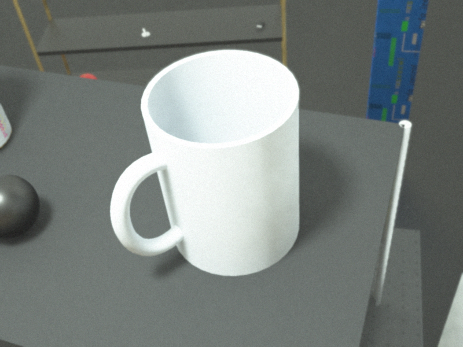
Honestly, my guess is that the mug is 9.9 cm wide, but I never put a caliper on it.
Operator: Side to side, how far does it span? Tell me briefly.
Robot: 8.8 cm or so.
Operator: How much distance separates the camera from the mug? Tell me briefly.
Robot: Looks like 29.7 cm.
